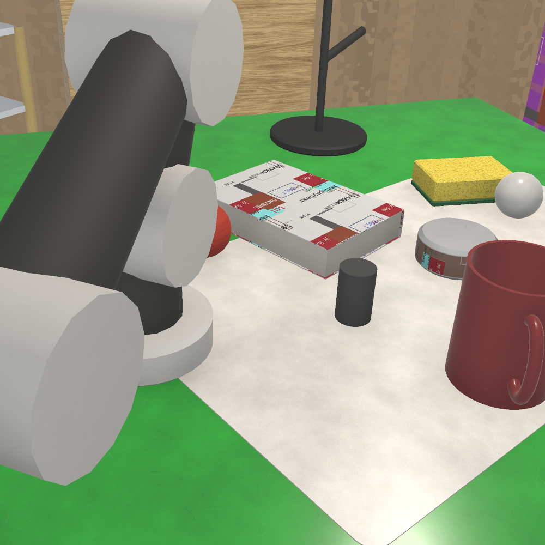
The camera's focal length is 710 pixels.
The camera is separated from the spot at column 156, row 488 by 49 cm.
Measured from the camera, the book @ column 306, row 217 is 78 cm away.
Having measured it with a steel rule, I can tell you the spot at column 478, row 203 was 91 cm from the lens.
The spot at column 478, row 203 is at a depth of 91 cm.
